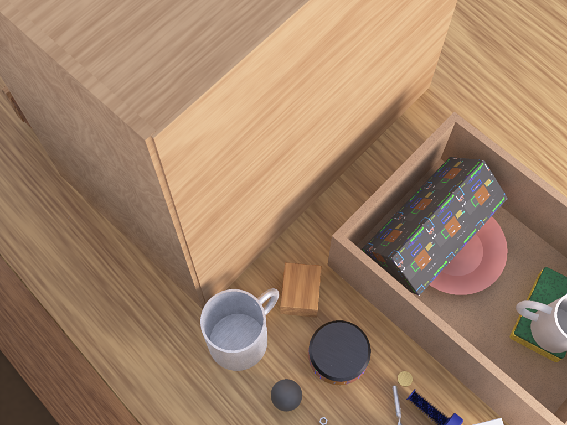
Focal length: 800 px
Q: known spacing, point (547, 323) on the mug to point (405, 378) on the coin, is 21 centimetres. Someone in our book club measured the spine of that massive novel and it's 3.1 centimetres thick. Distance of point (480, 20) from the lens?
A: The camera is 135.8 centimetres from point (480, 20).
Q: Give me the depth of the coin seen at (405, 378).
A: 112.1 centimetres from the camera.
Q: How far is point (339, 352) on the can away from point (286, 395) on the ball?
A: Straight line: 9.4 centimetres.
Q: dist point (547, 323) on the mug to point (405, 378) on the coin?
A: Straight line: 21 centimetres.
